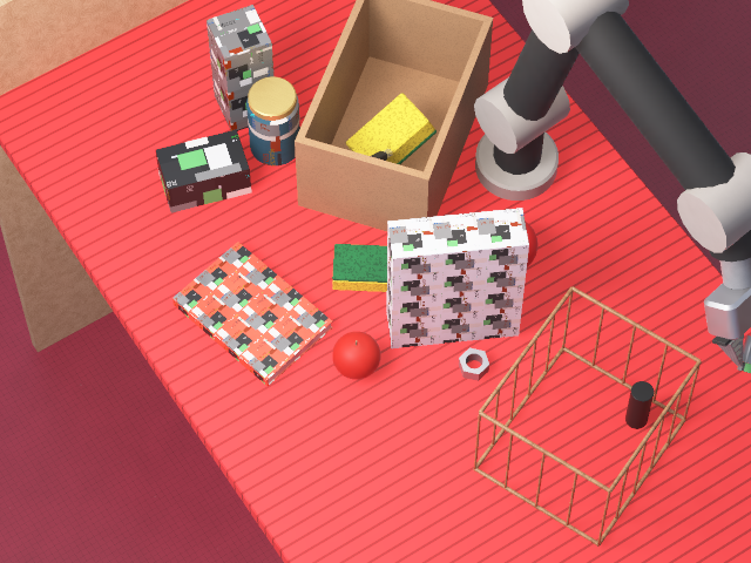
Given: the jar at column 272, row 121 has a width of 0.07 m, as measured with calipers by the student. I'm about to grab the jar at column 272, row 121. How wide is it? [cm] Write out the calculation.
True size = 7.0 cm, as given
No estimate is needed, so the answer is 7.0 cm.
